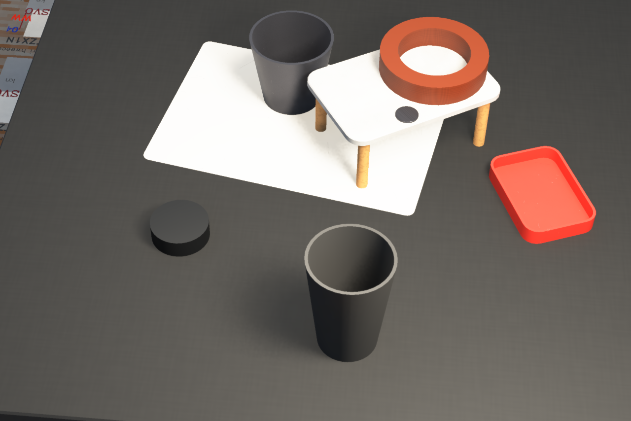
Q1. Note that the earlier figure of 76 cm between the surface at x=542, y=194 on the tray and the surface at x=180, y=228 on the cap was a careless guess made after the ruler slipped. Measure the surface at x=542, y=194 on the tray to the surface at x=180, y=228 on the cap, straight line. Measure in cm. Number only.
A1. 37.4

